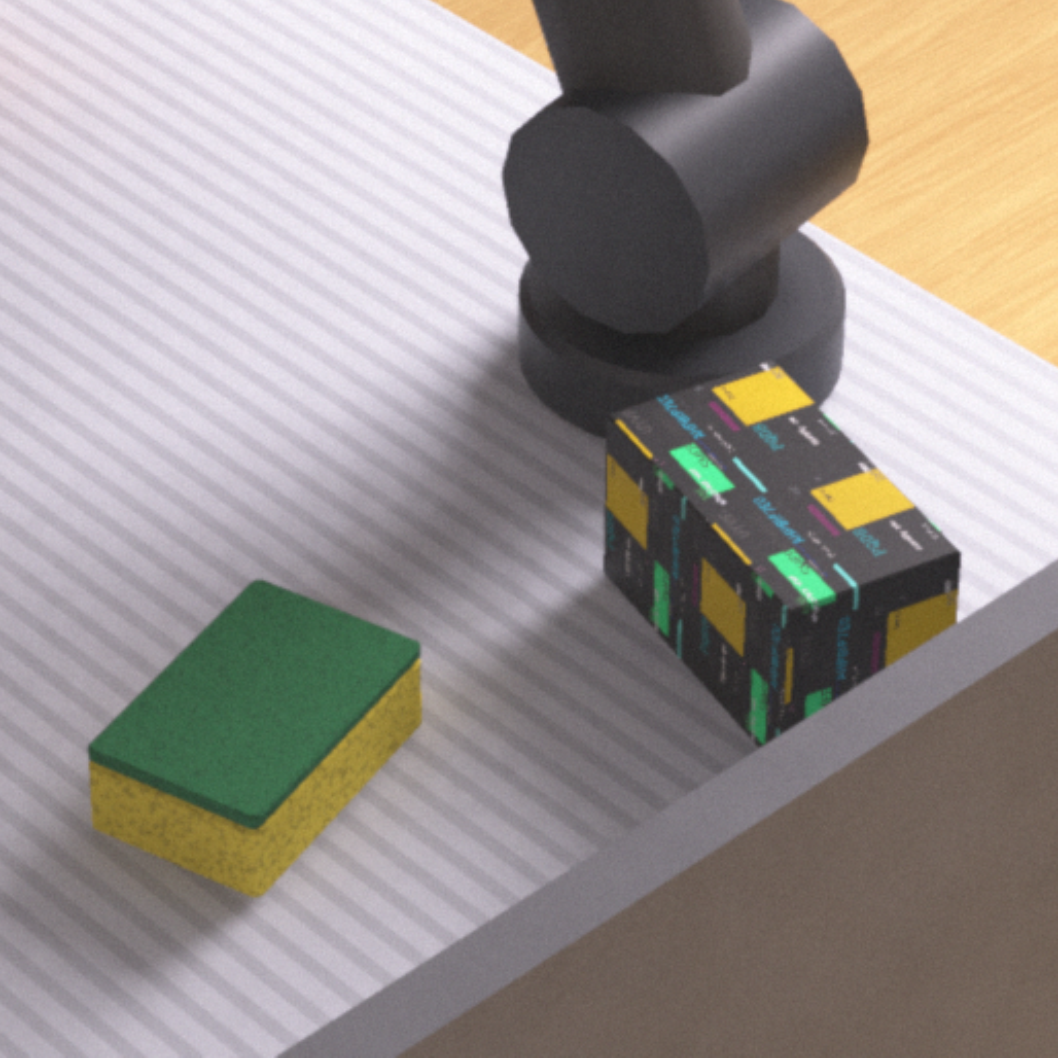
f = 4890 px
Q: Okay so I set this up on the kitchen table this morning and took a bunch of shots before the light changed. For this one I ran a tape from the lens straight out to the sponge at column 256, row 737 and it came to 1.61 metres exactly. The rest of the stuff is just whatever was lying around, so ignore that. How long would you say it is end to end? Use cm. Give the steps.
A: Depth = 161.0 cm (from the question)
Edges: (147, 851), (361, 620)
Span in the image = sqrt((361 - 147)^2 + (851 - 620)^2) = 315 px
Actual span = depth * span in the image / focal length = 161.0 * 315 / 4890 = 10.4 cm
